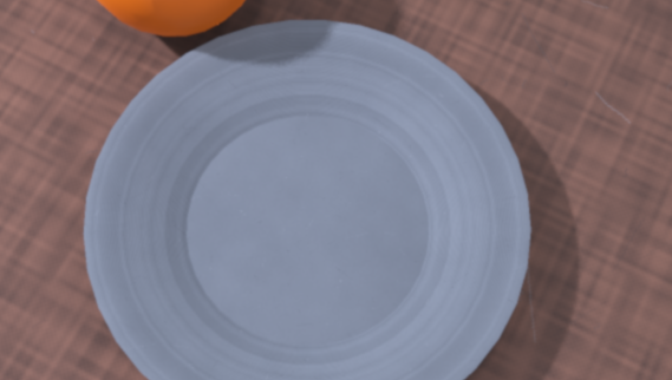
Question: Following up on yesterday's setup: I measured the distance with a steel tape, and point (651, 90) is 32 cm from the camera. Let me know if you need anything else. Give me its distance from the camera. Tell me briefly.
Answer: Depth: 32 cm.

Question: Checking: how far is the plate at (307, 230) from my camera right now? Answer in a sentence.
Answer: It's 29.5 cm away.

